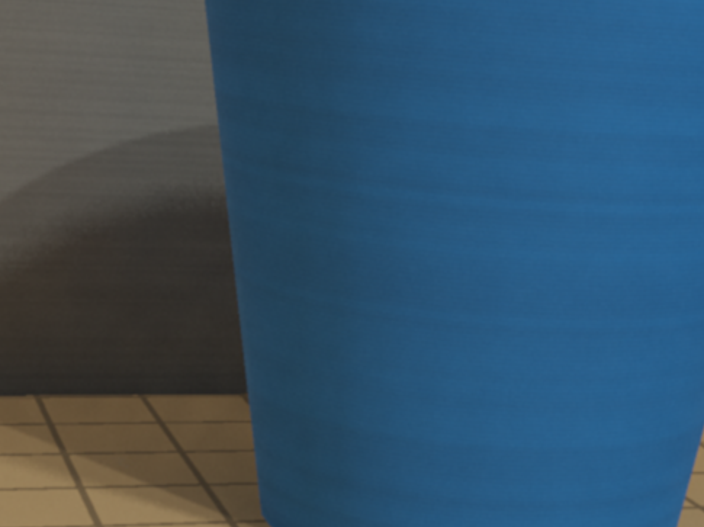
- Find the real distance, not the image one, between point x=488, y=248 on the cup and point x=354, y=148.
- 2 cm.
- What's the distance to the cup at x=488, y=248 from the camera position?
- 21.7 cm.
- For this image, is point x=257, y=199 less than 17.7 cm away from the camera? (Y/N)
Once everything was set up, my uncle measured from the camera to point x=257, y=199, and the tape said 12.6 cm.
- Y.
